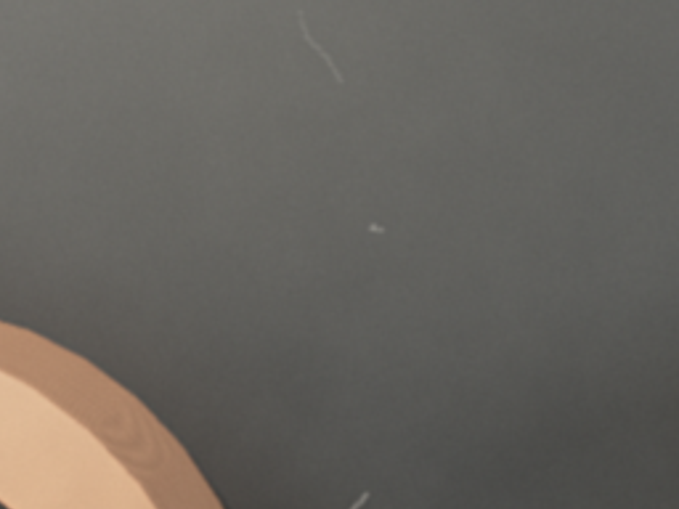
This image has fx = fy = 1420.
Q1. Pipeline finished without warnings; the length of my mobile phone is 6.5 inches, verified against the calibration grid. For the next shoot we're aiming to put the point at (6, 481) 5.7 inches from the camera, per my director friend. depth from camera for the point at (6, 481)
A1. Around 6.8 inches

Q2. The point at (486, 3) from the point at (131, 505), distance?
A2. Around 3.1 inches

